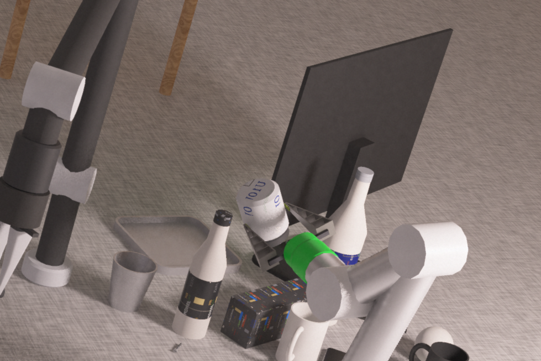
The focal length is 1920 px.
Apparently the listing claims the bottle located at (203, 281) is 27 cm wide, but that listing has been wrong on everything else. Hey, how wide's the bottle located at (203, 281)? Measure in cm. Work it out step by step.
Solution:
Distance from the camera ≈ 326.4 cm
Endpoints: (189, 268), (222, 279)
Span in pixels = √((222 − 189)² + (279 − 268)²) = 35 px
Real span = distance from the camera × span in pixels ÷ focal length = 326.4 × 35 ÷ 1920 = 6.0 cm
